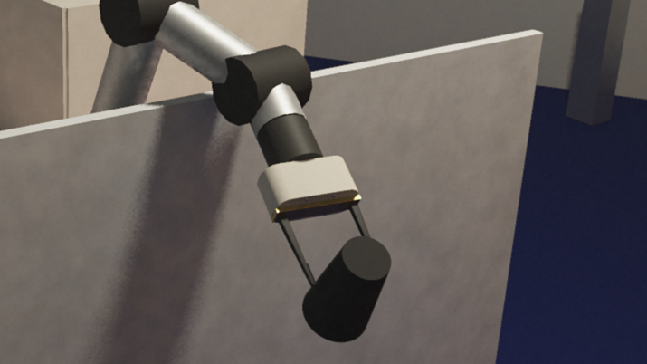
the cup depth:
119.6 cm.
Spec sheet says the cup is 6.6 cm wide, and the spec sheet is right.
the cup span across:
6.6 cm.
